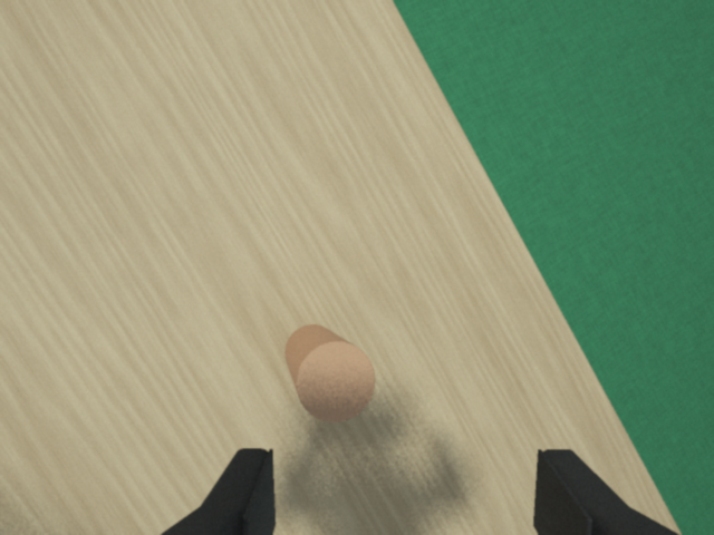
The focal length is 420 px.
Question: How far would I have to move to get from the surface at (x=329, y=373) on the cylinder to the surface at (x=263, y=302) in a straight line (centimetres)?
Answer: 9

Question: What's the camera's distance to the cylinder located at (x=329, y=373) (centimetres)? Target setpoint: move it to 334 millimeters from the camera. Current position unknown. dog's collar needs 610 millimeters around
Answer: 17

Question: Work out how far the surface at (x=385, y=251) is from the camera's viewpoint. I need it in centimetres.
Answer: 26.4

